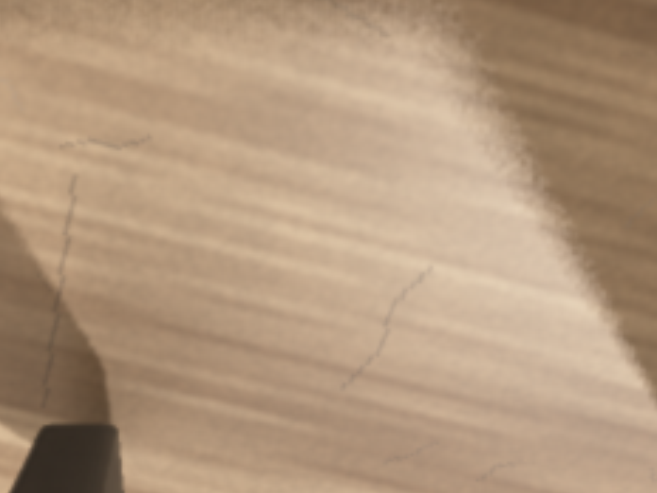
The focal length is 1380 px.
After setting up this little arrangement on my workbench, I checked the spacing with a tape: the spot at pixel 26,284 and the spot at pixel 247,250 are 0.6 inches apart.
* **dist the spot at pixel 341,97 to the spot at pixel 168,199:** 0.5 inches
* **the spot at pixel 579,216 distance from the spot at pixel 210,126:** 1 inch
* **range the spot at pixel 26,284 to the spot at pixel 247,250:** 0.6 inches
